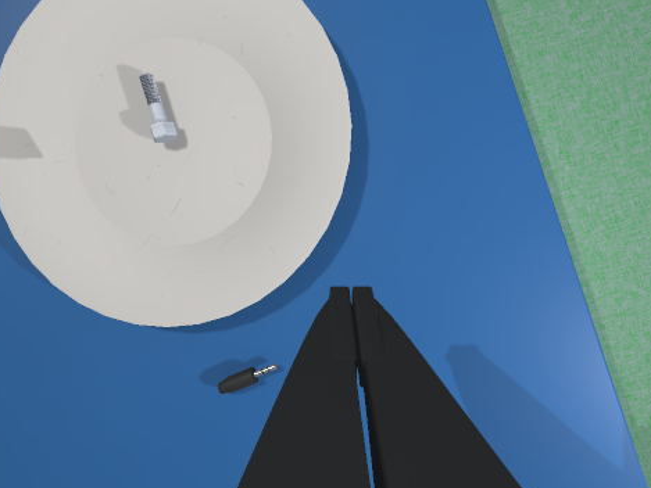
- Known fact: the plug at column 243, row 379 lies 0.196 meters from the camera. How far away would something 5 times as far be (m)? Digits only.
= 0.98
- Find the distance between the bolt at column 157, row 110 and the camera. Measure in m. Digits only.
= 0.191
